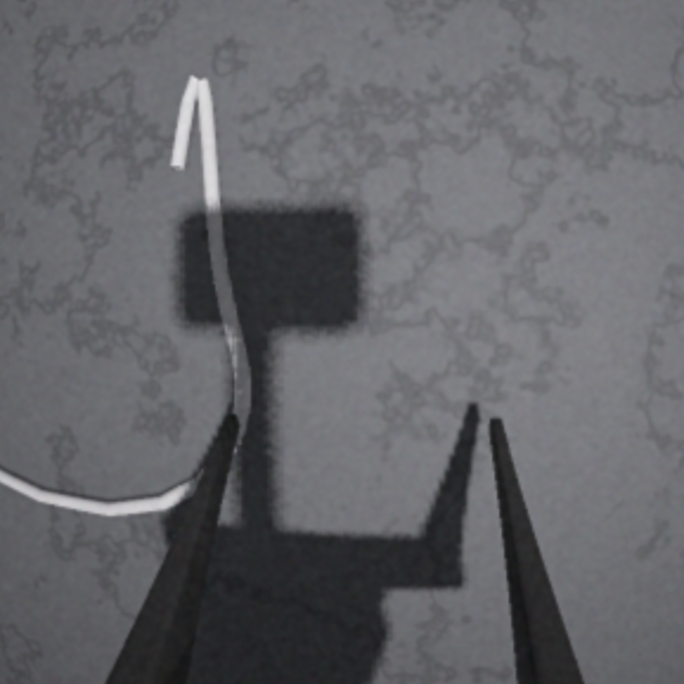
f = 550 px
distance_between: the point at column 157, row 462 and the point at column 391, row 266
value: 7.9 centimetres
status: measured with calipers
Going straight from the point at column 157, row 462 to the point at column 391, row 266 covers 7.9 centimetres.
